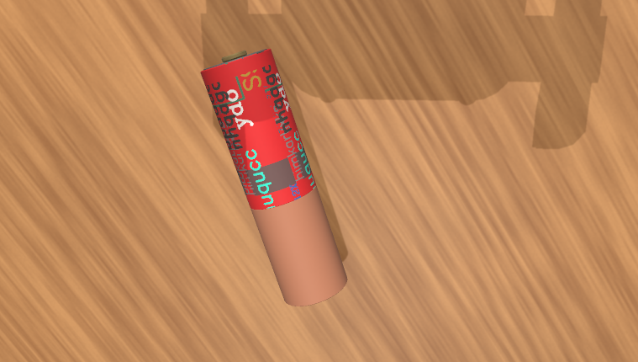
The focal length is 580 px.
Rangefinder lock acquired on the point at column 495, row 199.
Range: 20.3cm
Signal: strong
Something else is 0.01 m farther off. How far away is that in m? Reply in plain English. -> That comes to 0.213 m.
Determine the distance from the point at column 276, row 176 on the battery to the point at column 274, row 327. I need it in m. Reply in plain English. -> It comes to 0.071 m.
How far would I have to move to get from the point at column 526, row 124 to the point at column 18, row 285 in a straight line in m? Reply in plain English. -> Straight line: 0.199 m.
